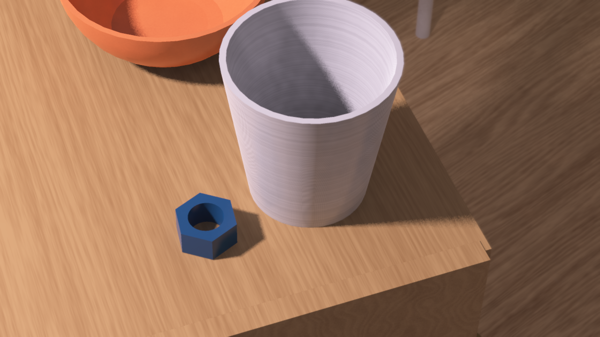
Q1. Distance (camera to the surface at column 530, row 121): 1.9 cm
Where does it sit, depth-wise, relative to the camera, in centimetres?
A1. 1.9 cm can't be right. It looks like about 274.8 cm.

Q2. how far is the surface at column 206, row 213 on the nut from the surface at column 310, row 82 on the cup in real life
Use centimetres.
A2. 7.9 cm.

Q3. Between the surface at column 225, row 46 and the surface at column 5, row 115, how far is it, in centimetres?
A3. 14.4 cm.

